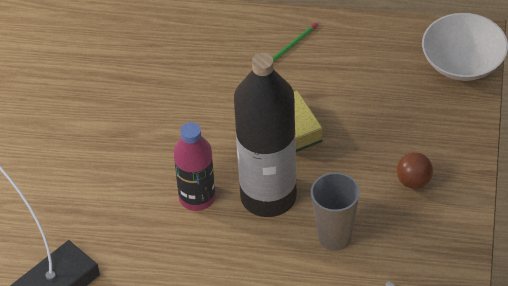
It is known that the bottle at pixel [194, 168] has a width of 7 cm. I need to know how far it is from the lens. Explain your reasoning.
True span = 7.0 cm (given)
Edge pixels: (175, 168), (212, 164)
Span in pixels = √((212 - 175)² + (168 - 164)²) = 37 px
Focal length ≈ 1760 px
Depth = focal length · true span / span in pixels = 1760 · 7.0 / 37 = 333.0 cm
